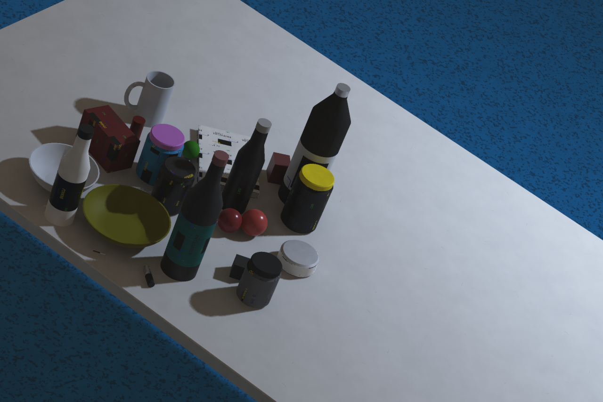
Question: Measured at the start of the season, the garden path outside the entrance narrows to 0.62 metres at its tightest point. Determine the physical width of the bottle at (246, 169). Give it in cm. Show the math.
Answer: Distance from the camera ≈ 357.6 cm
Endpoints: (235, 160), (261, 170)
Size in pixels = √((261 − 235)² + (170 − 160)²) = 28 px
Focal length ≈ 1710 px
Actual size = distance from the camera × size in pixels / focal length = 357.6 × 28 / 1710 = 5.9 cm
